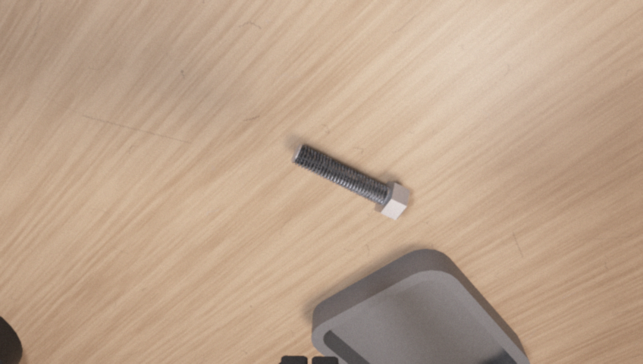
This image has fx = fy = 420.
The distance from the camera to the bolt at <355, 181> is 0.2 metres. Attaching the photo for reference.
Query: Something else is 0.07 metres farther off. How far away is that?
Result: 0.27 metres.
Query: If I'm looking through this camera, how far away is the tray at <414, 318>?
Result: Approximately 0.26 metres.
